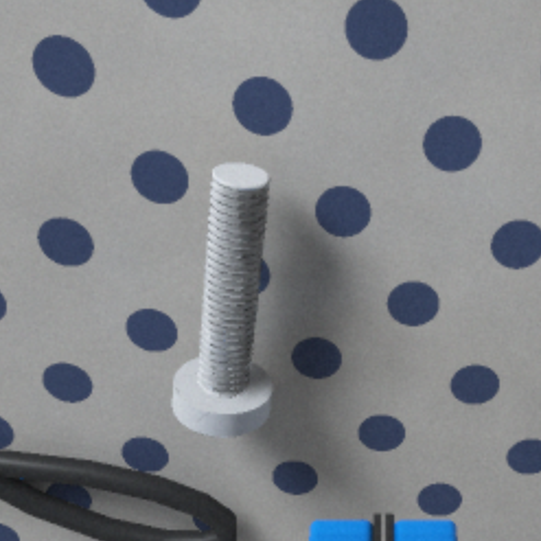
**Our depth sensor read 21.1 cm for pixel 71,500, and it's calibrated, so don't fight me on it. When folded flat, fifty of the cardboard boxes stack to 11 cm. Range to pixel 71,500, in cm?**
21.1 cm

